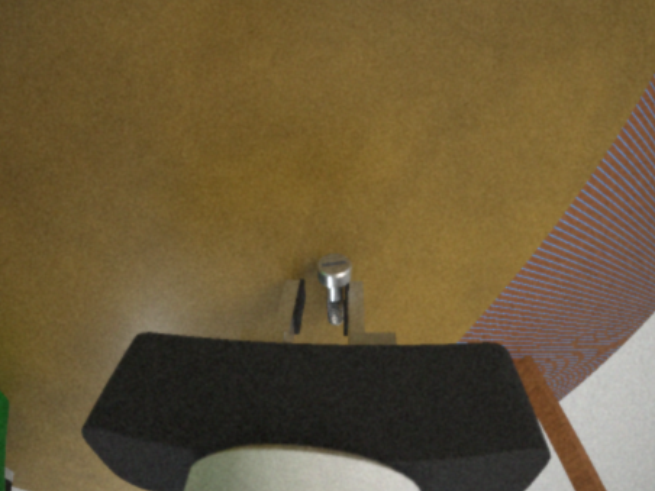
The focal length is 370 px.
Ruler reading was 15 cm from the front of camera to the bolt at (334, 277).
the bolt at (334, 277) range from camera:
15 cm
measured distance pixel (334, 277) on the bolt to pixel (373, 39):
9.2 cm
